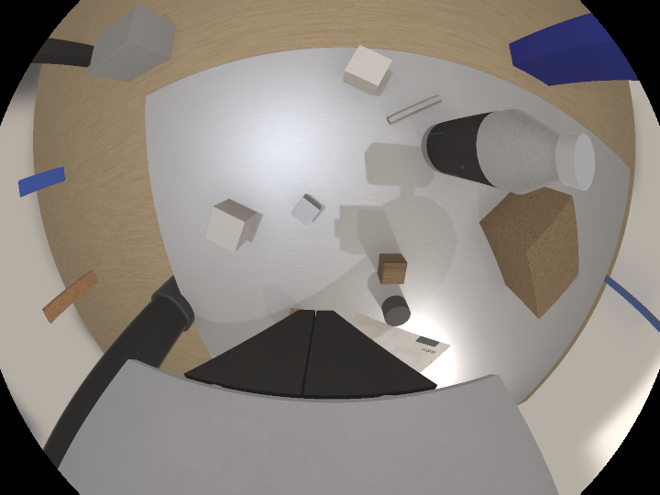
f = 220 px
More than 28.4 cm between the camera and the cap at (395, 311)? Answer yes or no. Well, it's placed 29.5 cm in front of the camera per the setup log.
Yes.

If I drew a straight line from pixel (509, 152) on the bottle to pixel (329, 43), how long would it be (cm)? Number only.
131.3

